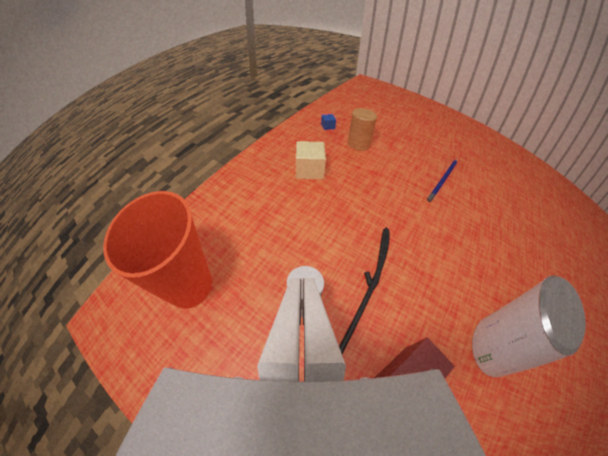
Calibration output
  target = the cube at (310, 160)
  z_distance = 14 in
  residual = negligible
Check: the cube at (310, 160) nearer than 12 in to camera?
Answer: no
